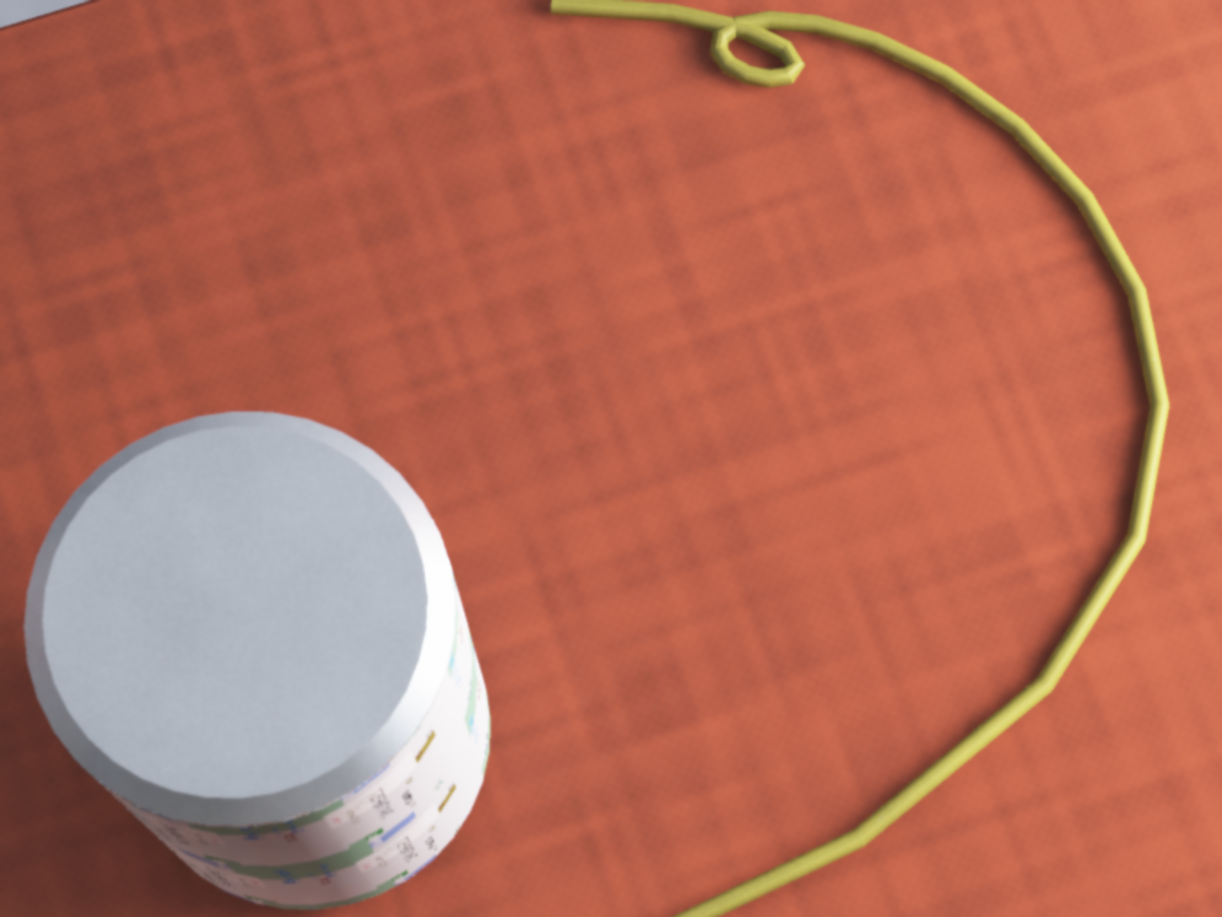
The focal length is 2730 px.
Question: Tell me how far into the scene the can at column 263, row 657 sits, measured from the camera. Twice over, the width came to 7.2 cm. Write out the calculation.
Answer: Actual size = 7.2 cm, as given
Opposite edges: (128, 809), (418, 499)
Size in the image = sqrt((418 - 128)**2 + (809 - 499)**2) = 424 px
Distance from the camera = focal length * actual size / size in the image = 2730 * 7.2 / 424 = 46.4 cm
